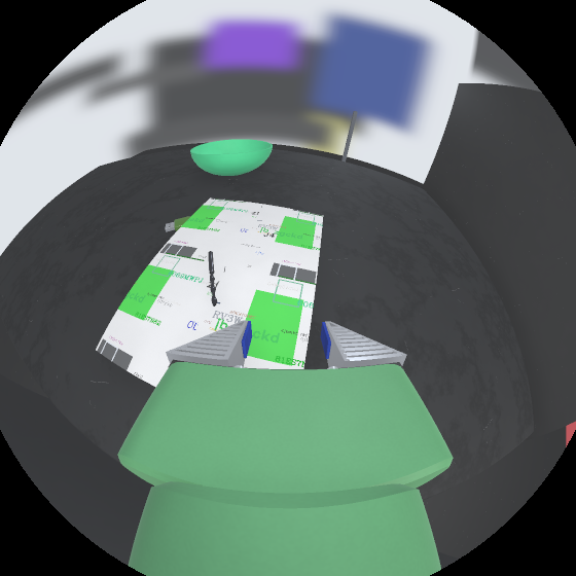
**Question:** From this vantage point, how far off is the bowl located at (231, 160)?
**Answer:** 26.4 cm.

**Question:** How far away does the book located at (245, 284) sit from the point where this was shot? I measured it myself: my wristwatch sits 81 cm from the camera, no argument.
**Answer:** 14.6 cm.

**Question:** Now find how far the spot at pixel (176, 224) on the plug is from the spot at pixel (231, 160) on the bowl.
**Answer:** 14.9 cm.

